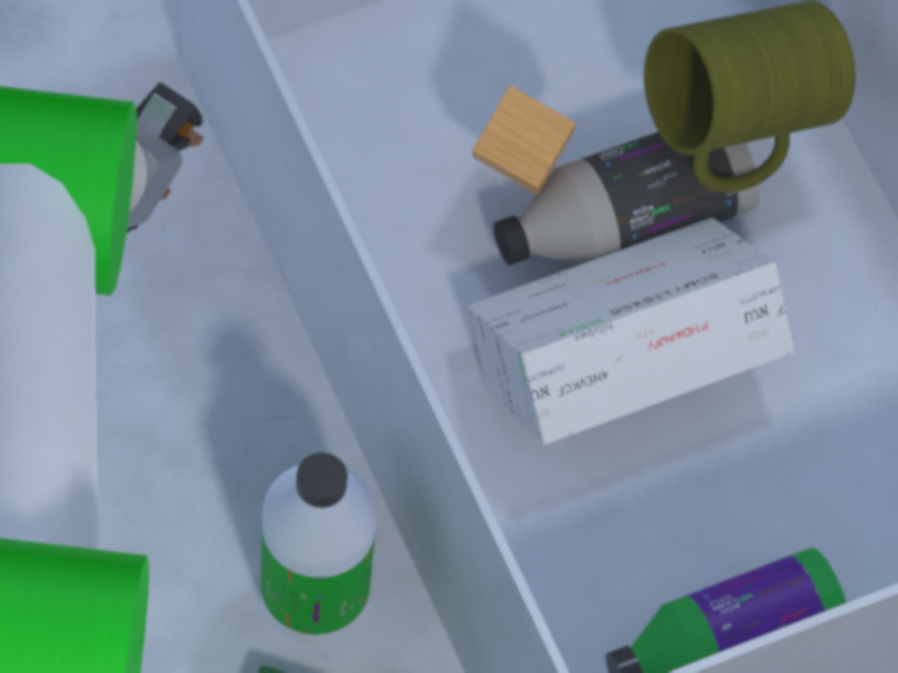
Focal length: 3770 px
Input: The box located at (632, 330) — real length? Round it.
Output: 0.2 meters
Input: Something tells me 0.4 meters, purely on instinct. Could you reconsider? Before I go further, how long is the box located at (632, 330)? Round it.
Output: 0.2 meters
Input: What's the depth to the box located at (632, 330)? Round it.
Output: 2.3 meters
